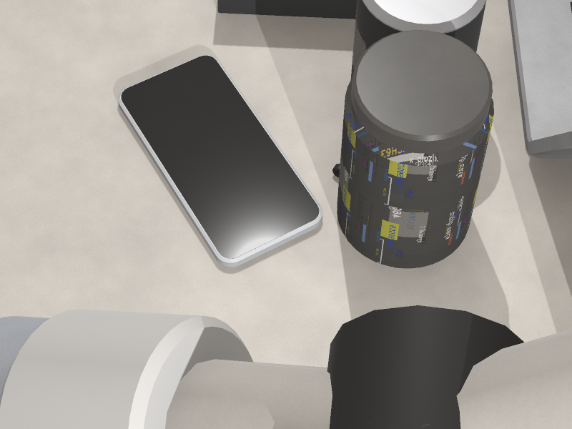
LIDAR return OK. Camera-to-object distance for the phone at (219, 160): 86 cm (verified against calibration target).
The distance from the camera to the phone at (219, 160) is 86 cm.
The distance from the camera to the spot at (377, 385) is 36.3 cm.
